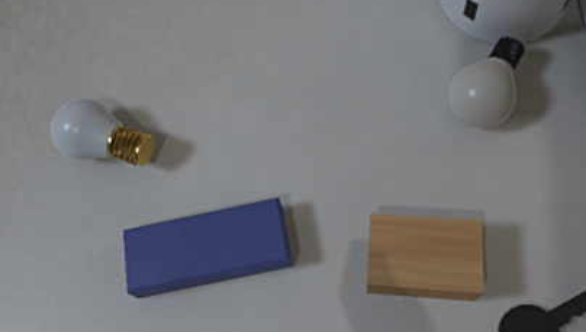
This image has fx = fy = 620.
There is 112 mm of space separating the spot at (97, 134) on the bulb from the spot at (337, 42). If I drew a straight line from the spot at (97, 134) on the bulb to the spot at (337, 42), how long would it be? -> 112 mm.
